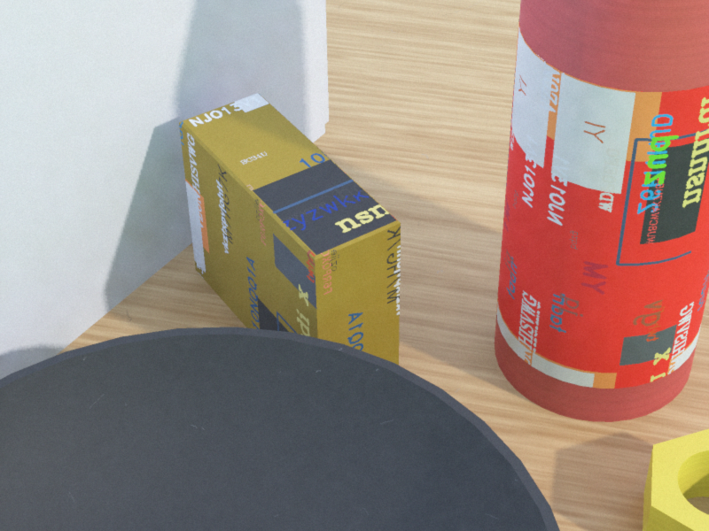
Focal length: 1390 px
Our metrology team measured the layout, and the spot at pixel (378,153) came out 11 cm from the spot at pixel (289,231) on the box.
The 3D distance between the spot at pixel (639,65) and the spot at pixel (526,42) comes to 3 cm.
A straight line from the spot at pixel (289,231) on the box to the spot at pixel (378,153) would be 11 cm long.
